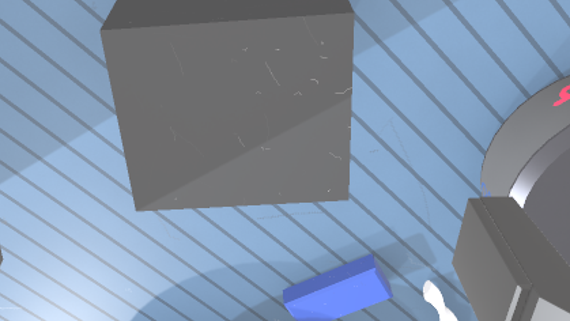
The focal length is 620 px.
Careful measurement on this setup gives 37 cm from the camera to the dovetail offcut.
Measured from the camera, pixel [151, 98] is 15 cm away.
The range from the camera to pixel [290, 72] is 15 cm.
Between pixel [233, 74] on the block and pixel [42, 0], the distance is 11 cm.
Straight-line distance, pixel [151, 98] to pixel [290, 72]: 3 cm.
